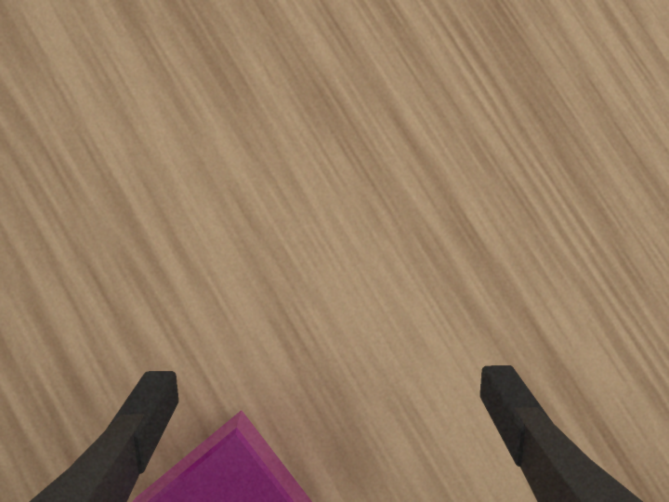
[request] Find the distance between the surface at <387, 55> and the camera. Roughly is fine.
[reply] 24 cm
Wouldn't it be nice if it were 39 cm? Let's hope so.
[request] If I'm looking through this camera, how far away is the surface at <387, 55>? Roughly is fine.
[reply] 24 cm
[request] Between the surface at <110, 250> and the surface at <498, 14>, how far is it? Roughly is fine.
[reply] 21 cm
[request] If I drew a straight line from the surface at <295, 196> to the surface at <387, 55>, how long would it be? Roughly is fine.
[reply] 8 cm
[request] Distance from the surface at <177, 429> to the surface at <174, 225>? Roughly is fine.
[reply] 8 cm
